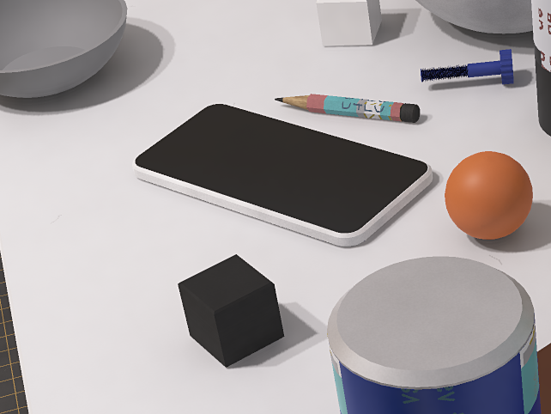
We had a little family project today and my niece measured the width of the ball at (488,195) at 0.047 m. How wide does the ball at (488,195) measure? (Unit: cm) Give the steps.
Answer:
True span = 4.7 cm (from the question)
Answer: 4.7 cm
